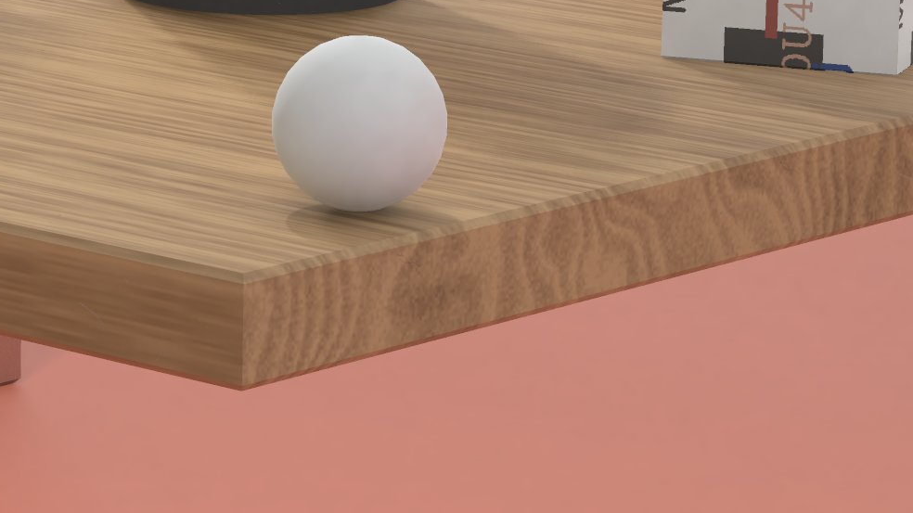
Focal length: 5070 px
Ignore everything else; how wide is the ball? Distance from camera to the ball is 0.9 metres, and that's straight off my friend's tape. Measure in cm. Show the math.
Depth ≈ 90.0 cm (given)
Endpoints: (272, 123), (446, 123)
Size in the image = 446 - 272 = 174 px
True size = depth * size in the image / focal length = 90.0 * 174 / 5070 = 3.1 cm
